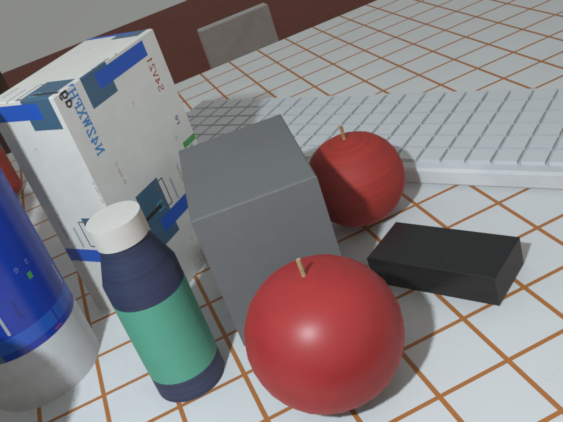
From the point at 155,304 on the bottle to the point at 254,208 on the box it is 7.5cm.
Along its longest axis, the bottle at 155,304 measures 12.3cm.
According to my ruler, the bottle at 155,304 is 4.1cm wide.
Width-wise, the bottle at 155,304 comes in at 4.1cm.
